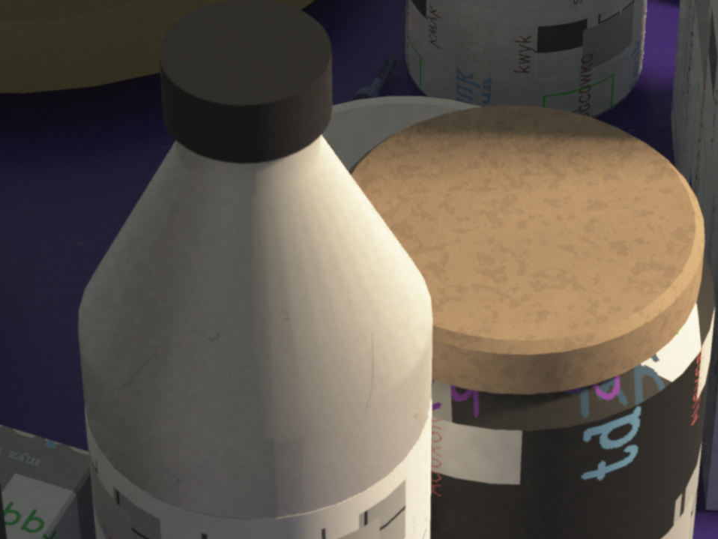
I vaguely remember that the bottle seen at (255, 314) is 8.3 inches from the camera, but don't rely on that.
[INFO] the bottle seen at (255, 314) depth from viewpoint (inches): 21.7
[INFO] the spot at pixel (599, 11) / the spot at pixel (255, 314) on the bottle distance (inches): 11.5
